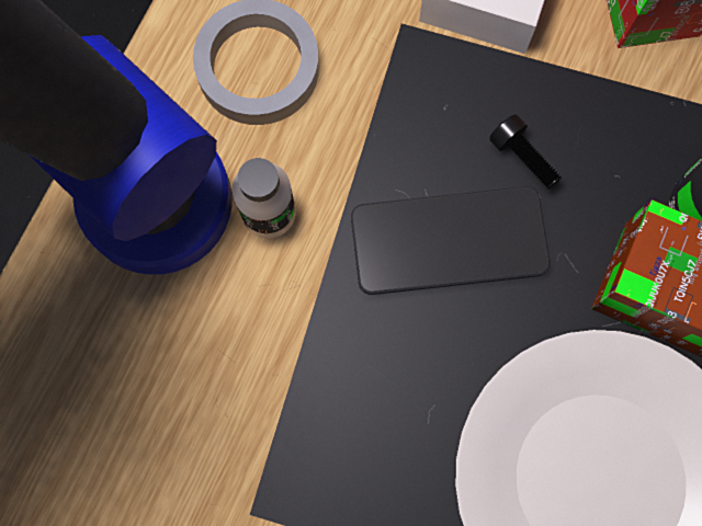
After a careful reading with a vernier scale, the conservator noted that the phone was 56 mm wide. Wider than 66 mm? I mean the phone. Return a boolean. False
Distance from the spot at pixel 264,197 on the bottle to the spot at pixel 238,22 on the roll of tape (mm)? 145 mm.
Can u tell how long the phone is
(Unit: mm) 116 mm.
